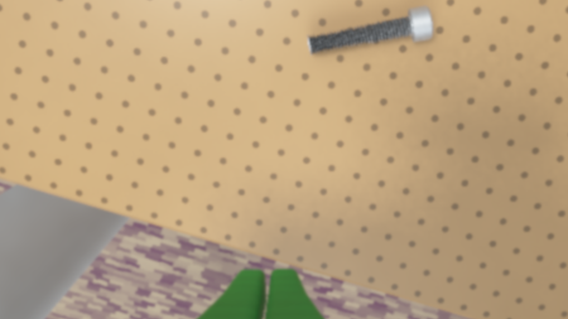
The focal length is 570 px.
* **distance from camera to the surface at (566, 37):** 0.21m.
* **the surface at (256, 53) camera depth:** 0.22m.
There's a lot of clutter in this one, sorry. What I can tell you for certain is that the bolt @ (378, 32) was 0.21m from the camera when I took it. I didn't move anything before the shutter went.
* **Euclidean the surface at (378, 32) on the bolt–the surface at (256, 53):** 0.05m.
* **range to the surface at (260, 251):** 0.25m.
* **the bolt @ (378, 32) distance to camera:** 0.21m.
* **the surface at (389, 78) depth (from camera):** 0.22m.
